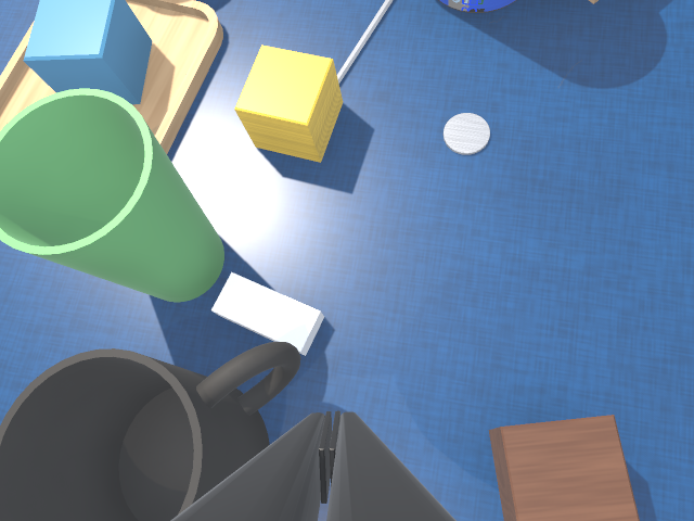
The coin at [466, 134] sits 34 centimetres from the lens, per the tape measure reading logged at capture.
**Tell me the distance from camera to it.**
34 centimetres.

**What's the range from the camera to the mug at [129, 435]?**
30.7 centimetres.

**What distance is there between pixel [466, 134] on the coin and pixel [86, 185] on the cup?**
21.3 centimetres.

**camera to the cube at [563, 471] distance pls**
23.5 centimetres.

